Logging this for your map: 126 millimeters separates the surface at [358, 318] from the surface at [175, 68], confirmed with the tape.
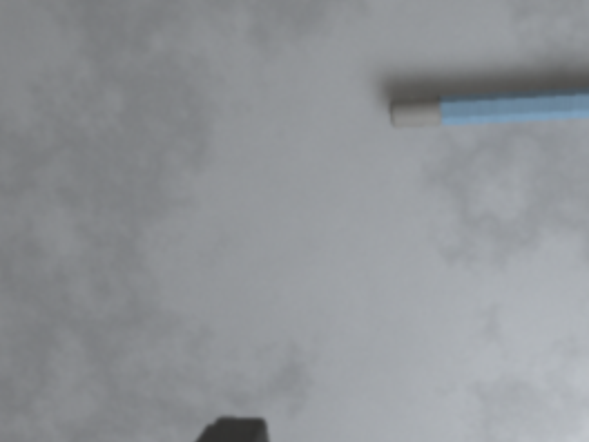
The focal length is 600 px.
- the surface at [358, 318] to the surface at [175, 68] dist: 126 millimeters
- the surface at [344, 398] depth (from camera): 285 millimeters
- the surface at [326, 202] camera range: 273 millimeters
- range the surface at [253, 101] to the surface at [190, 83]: 26 millimeters
